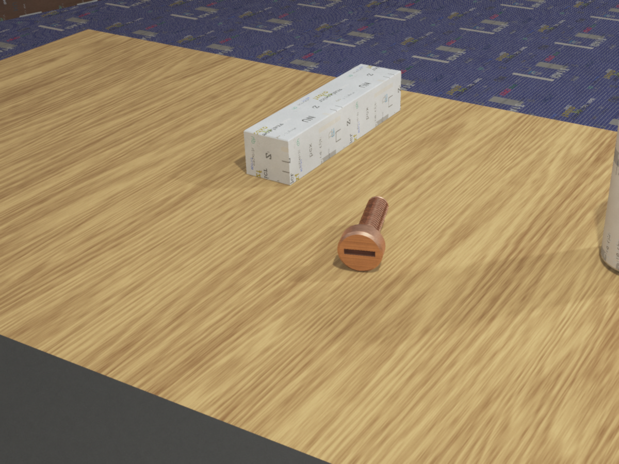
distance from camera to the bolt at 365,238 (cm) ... 59.7
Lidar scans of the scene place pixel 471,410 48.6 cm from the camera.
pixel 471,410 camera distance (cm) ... 48.6
